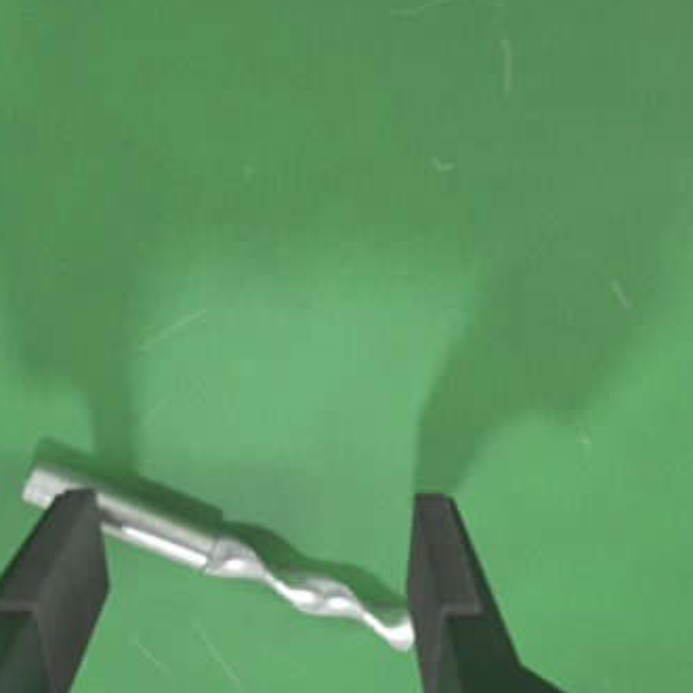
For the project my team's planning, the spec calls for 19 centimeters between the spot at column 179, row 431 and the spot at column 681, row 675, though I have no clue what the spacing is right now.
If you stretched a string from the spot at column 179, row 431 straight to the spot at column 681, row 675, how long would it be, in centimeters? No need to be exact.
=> Straight line: 14 centimeters.
